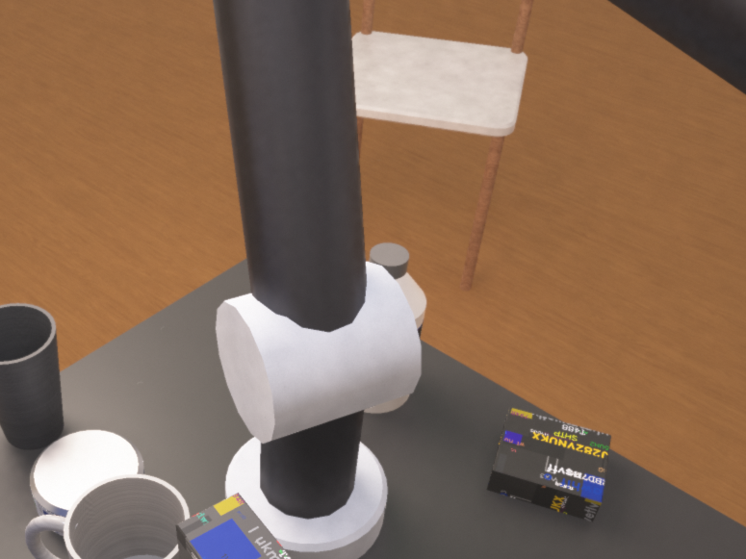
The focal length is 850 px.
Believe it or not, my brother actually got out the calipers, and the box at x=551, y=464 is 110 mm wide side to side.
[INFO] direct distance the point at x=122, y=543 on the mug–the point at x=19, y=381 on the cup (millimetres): 195
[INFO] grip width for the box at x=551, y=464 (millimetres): 110
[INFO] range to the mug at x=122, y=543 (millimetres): 825
